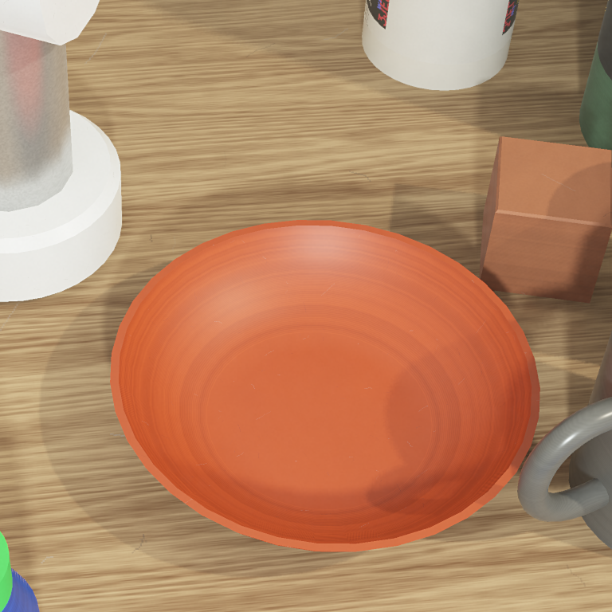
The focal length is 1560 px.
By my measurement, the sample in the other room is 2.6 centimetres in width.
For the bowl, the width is 15.2 centimetres.
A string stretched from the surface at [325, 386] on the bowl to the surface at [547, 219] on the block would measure 10.6 centimetres.
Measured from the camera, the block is 59.2 centimetres away.
